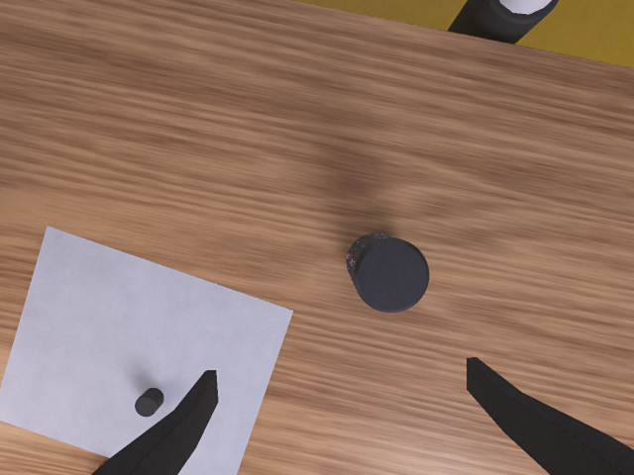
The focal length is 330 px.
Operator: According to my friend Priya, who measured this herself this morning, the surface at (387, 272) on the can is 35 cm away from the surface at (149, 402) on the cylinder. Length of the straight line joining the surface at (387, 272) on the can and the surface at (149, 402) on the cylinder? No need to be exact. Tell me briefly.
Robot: 35 cm, as you mentioned.
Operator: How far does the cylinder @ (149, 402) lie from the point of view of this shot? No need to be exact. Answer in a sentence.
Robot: It's 43 cm away.
